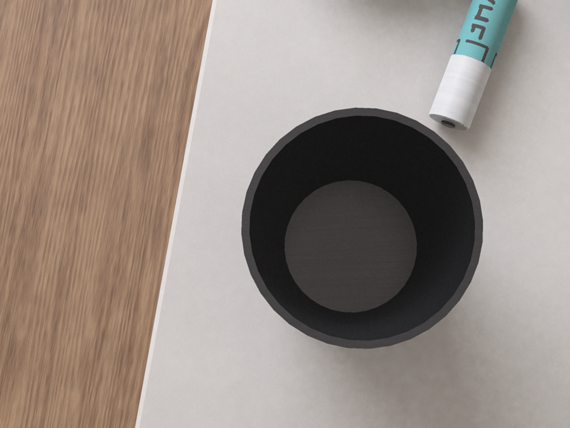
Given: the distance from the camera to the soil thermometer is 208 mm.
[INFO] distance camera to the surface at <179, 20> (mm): 1558
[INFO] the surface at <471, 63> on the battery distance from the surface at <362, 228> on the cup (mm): 84
